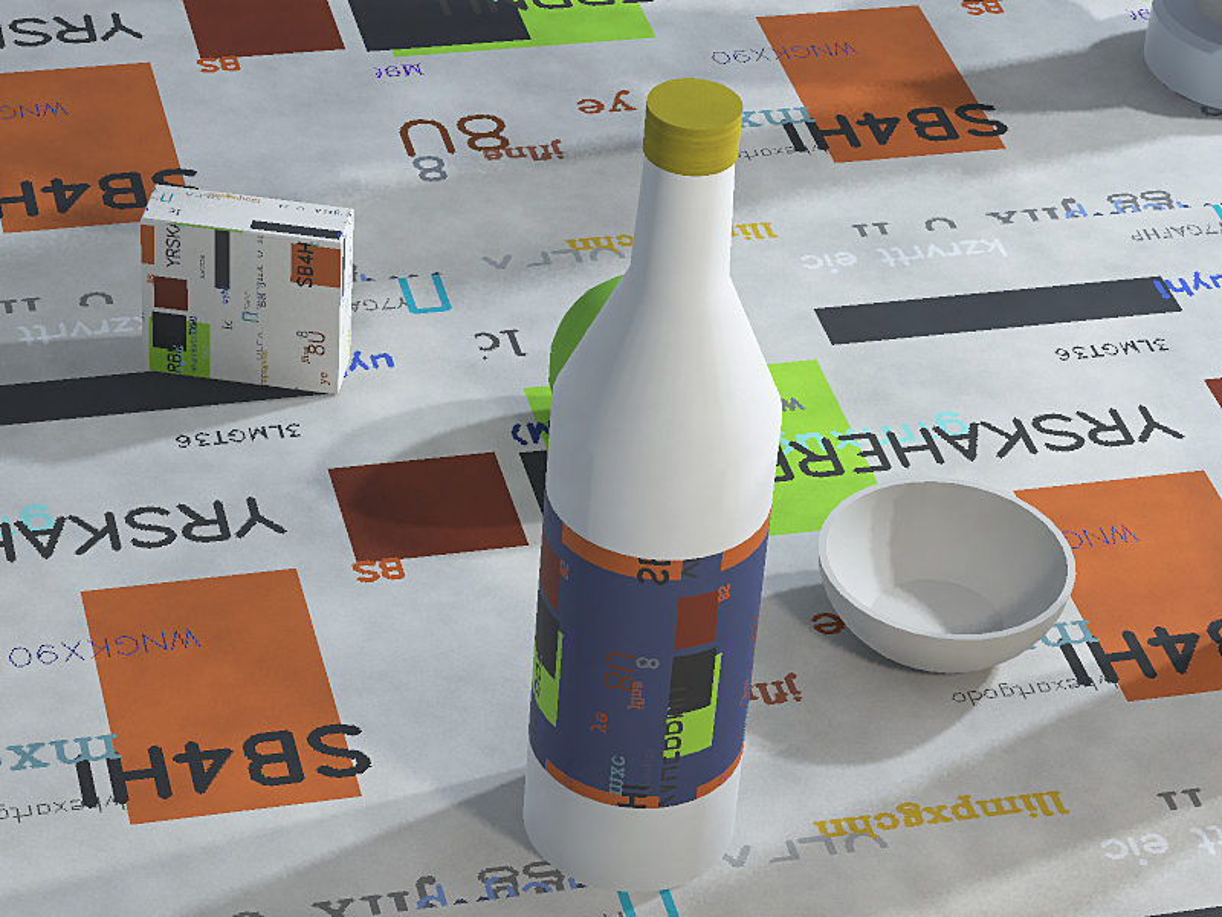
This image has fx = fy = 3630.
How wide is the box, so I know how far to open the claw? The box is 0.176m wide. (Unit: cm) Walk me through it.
True size ~ 17.6 cm (from the question)
So the width is 17.6 cm.
